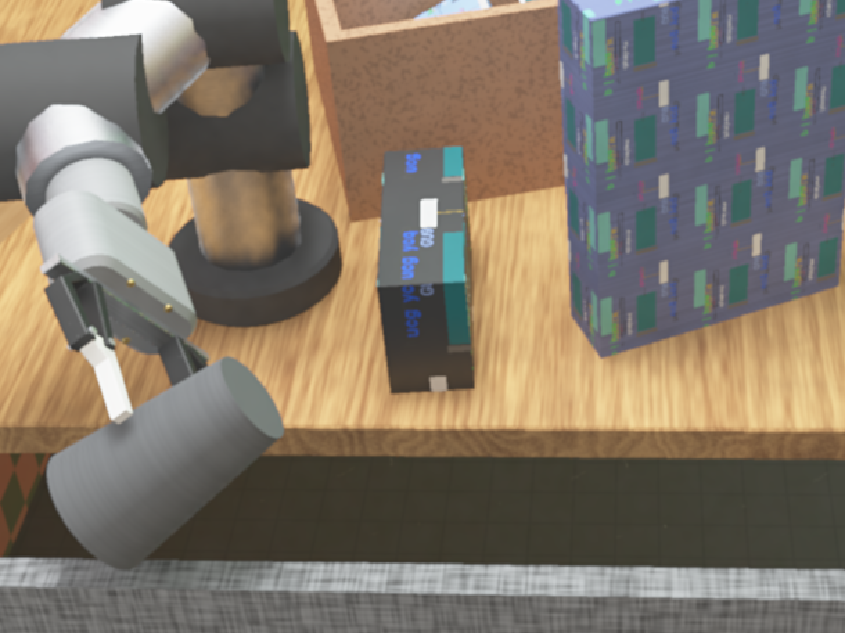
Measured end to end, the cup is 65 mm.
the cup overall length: 65 mm
